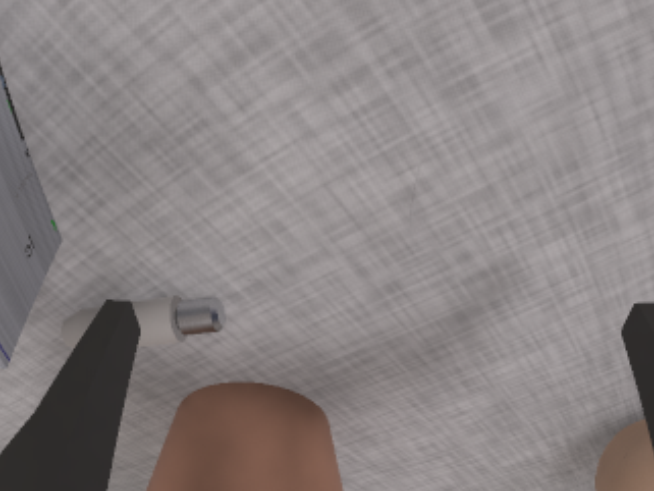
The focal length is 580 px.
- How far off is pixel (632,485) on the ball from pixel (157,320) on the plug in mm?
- 195 mm.
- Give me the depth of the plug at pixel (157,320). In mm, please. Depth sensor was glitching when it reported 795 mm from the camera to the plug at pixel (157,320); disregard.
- 167 mm.
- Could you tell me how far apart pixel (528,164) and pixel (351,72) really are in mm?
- 53 mm.
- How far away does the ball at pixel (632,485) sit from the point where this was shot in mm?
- 201 mm.
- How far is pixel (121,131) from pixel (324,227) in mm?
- 60 mm.
